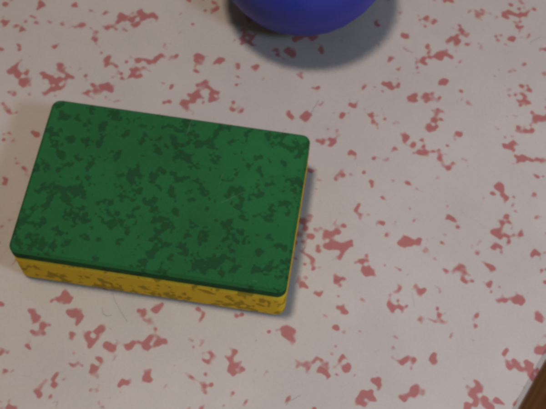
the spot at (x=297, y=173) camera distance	35.1 cm.
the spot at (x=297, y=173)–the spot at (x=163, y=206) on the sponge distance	5 cm.
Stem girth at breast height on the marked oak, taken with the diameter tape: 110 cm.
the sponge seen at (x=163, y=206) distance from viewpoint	34.4 cm.
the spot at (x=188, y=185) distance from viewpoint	34.9 cm.
